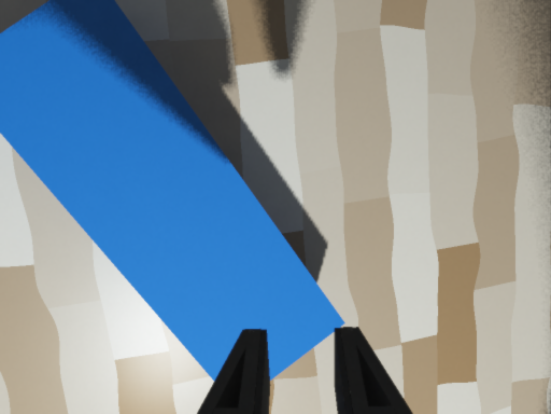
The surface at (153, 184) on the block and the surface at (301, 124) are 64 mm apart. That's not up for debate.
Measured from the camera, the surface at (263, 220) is 145 mm away.
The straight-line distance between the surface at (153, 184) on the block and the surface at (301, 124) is 64 mm.
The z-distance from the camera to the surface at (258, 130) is 172 mm.
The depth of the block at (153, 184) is 136 mm.
